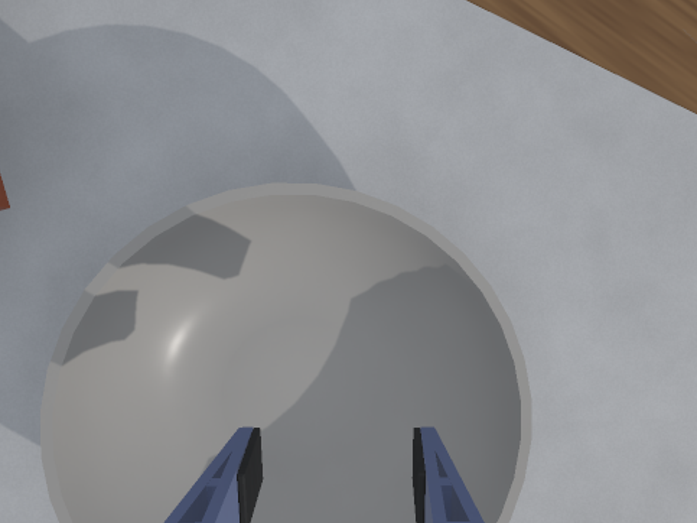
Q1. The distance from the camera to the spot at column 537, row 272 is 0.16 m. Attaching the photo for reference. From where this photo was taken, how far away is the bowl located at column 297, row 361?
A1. Approximately 0.156 m.

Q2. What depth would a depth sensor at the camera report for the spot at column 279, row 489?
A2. Approximately 0.156 m.

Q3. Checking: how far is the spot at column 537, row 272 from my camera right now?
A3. 0.16 m.

